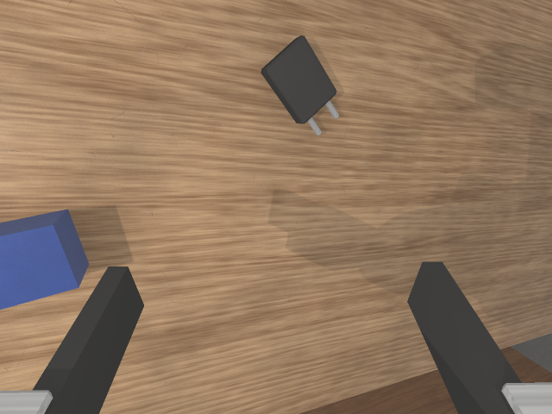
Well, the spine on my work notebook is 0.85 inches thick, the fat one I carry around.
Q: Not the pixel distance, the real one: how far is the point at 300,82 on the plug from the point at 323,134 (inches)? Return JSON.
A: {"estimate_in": 1.9}
